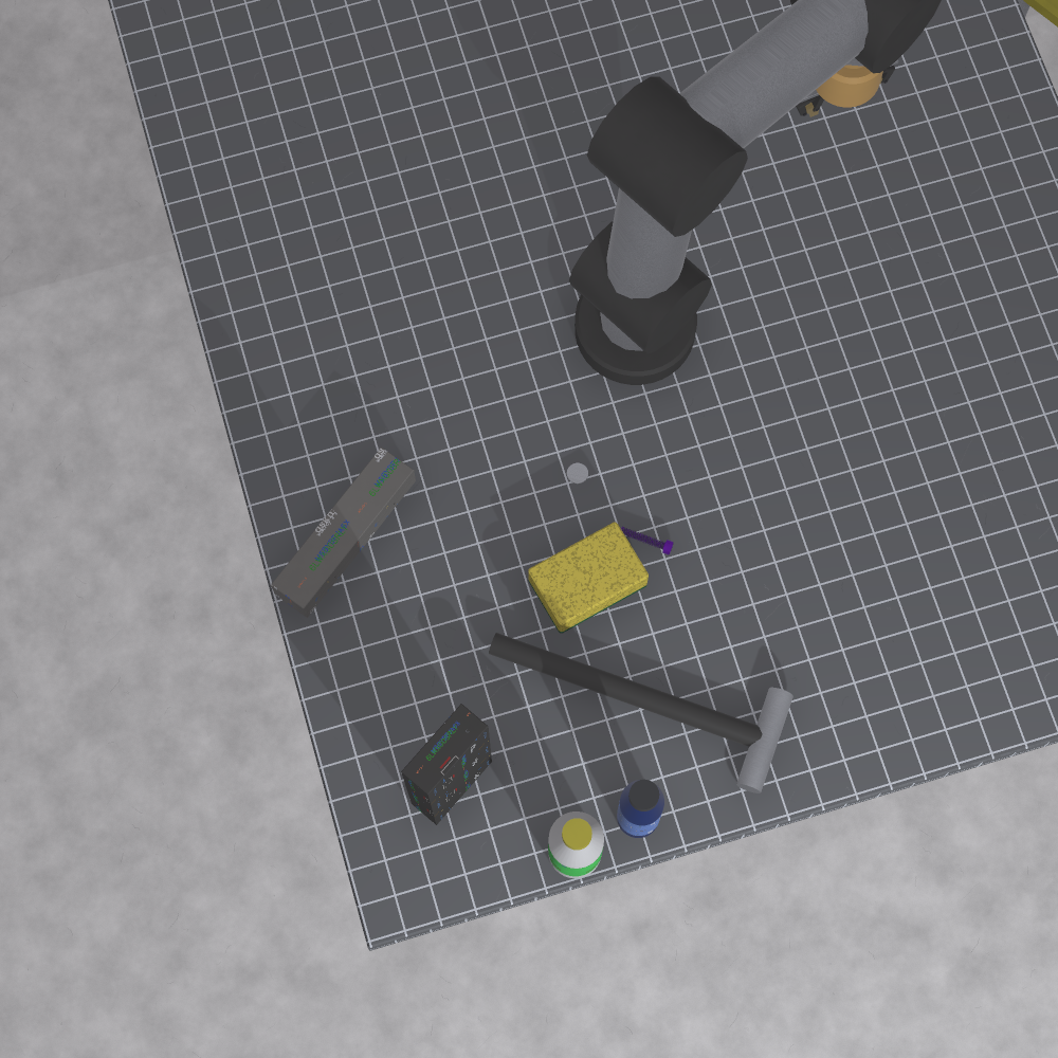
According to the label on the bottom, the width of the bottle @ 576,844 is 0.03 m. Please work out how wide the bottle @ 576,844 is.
0.03 m

